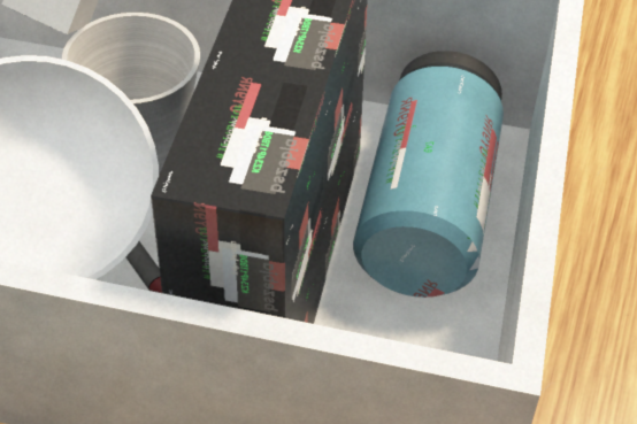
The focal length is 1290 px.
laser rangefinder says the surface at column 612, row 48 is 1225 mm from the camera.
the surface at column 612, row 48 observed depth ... 1225 mm.
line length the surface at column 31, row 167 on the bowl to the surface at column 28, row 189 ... 17 mm.
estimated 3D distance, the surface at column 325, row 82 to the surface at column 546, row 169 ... 166 mm.
